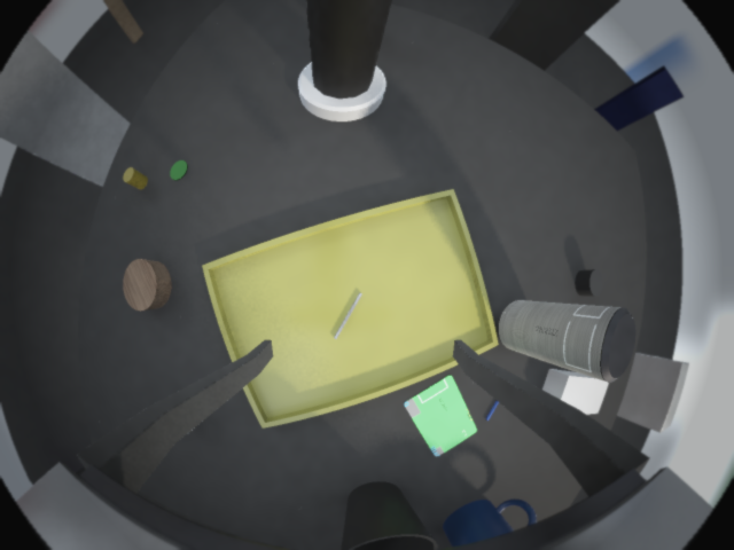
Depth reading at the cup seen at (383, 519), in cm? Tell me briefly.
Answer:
Close to 15.4 cm.
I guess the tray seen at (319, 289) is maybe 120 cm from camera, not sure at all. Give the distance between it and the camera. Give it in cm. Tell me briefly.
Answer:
21.7 cm or so.
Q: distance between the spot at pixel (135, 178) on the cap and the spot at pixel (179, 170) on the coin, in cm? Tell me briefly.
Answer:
That's roughly 5.1 cm.
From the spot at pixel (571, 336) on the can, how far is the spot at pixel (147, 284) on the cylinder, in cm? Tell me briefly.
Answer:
I get 34.6 cm.
